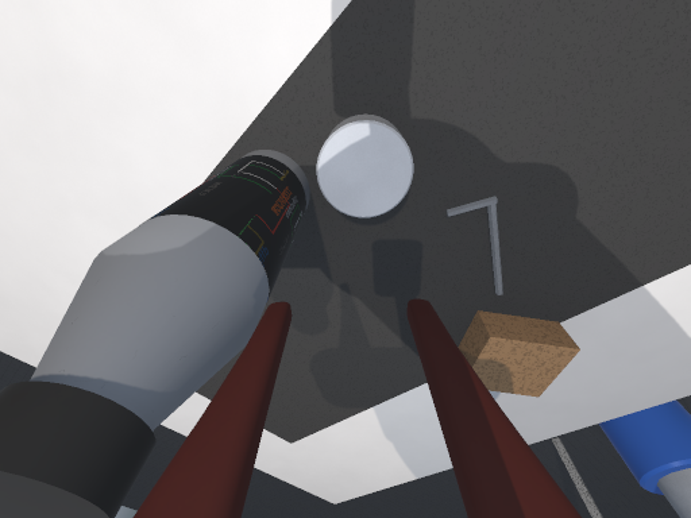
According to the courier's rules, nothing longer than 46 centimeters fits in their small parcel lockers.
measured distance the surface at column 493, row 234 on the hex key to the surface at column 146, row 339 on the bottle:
18.8 centimeters
